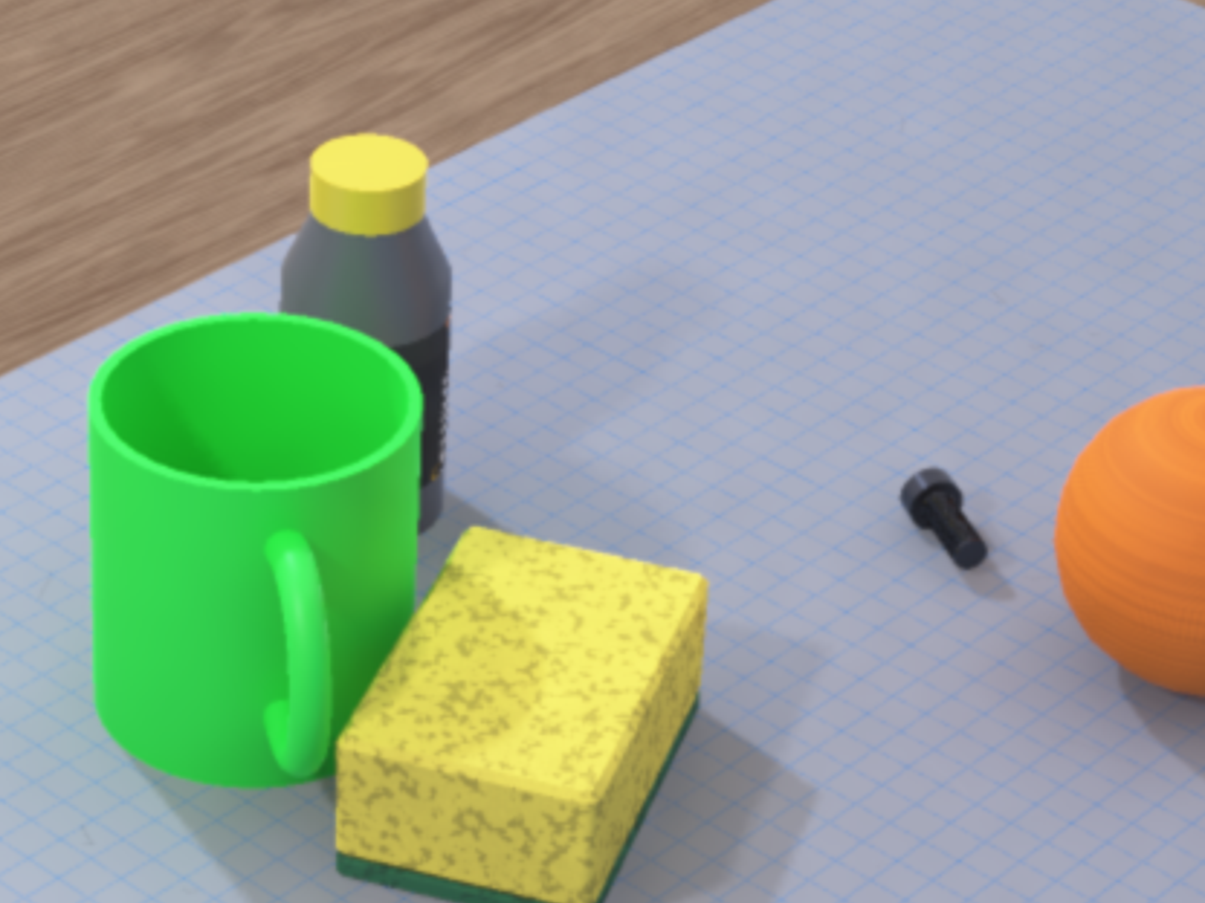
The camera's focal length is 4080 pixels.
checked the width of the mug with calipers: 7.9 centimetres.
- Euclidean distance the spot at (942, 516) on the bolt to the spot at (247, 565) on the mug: 22.1 centimetres
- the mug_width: 7.9 centimetres
